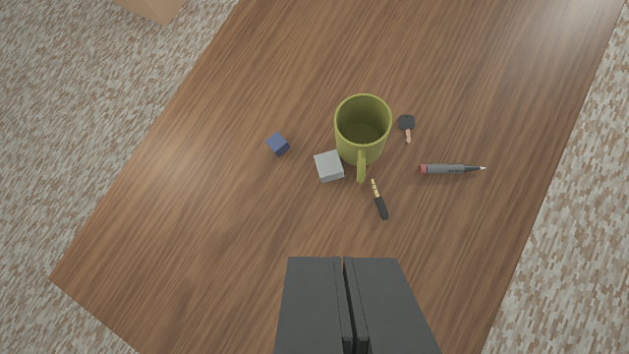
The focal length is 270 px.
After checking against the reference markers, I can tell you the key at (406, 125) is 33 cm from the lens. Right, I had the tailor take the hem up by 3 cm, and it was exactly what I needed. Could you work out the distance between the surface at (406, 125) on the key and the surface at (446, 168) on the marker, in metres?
0.07 meters

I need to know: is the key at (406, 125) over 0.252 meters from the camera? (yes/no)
Yes

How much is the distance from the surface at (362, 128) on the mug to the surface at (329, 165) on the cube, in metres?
0.072 meters

